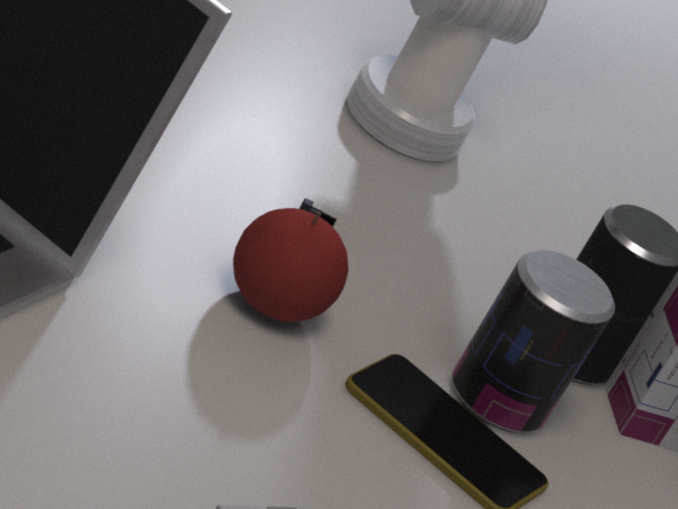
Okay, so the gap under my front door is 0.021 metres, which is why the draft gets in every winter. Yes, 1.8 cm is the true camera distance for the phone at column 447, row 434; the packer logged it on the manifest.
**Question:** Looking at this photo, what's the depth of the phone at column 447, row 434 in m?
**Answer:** That 1.8 cm doesn't fit this picture. I'd estimate 1.8 metres.

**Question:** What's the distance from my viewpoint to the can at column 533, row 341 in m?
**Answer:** 1.8 metres

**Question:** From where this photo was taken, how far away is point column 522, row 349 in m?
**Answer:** 1.8 metres

